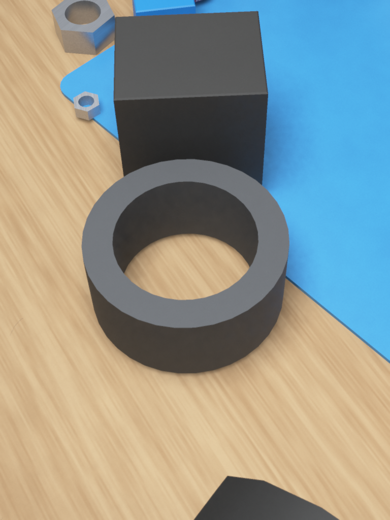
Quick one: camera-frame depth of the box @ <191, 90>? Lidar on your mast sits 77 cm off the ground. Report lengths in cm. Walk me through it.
True size ≈ 8.1 cm
Edges: (114, 95), (267, 98)
Size in the image = √((267 − 114)² + (98 − 95)²) = 153 px
Focal length ≈ 880 px
Depth = focal length × true size / size in the image = 880 × 8.1 / 153 = 46.6 cm
